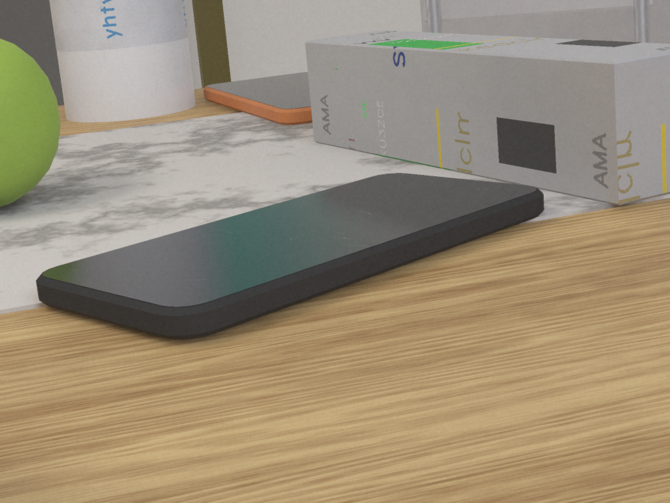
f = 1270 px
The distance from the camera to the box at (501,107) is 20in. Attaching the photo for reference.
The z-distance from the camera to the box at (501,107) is 20in.
